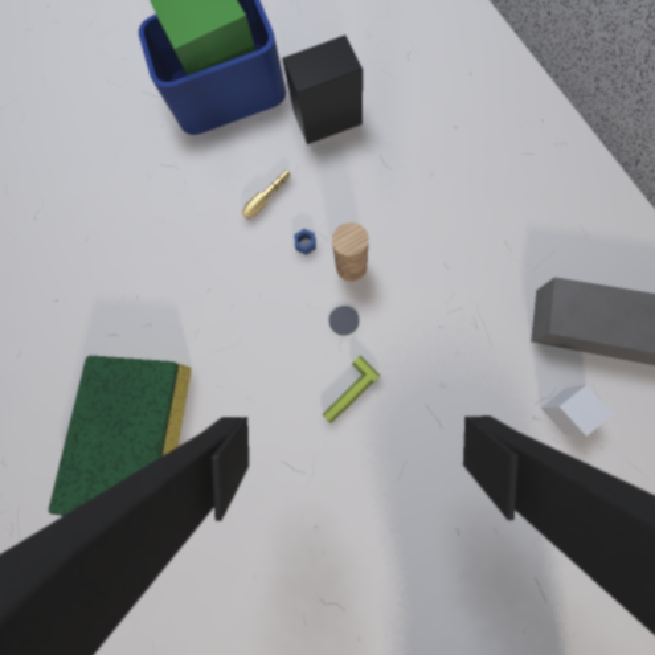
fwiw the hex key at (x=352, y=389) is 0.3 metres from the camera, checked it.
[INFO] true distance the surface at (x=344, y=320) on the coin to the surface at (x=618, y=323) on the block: 0.23 metres
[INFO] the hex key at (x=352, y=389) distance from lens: 0.3 metres
